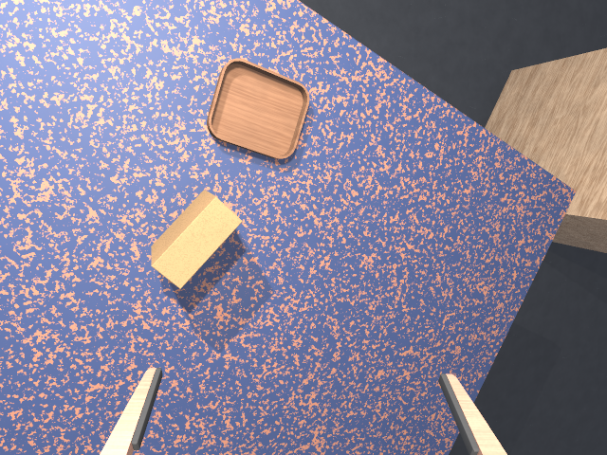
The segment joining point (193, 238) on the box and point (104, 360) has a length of 22 cm.
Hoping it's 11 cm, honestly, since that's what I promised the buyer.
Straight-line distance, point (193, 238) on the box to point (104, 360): 22 cm.
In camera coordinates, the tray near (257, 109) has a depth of 48 cm.
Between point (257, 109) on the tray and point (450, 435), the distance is 62 cm.
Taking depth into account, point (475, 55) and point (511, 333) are 125 cm apart.
